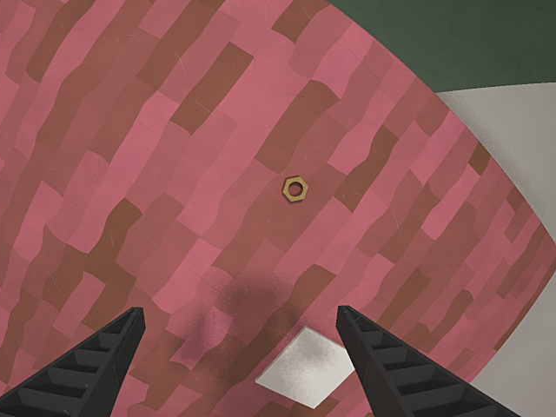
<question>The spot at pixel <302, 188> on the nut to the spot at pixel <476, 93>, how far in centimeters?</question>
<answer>116.1 centimeters</answer>
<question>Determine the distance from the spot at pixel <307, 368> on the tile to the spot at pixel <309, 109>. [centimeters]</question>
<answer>26.1 centimeters</answer>
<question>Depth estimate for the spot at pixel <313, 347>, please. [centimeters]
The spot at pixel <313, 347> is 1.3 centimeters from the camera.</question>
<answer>That 1.3 centimeters doesn't fit this picture. I'd estimate 34.1 centimeters.</answer>
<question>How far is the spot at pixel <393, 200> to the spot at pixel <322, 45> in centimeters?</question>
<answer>15.4 centimeters</answer>
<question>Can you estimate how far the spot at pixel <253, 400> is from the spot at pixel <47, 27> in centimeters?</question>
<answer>43.8 centimeters</answer>
